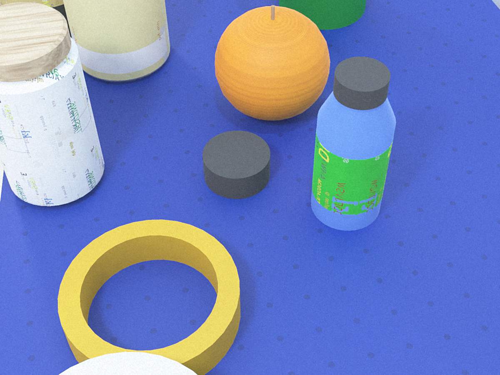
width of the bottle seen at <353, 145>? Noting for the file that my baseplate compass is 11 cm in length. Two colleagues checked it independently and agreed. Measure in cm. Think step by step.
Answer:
Depth: about 41.1 cm
Opposite edges: (315, 140), (391, 147)
Size in pixels = sqrt((391 - 315)^2 + (147 - 140)^2) = 76 px
Focal length: about 710 px
Physical size = depth * size in pixels / focal length = 41.1 * 76 / 710 = 4.4 cm
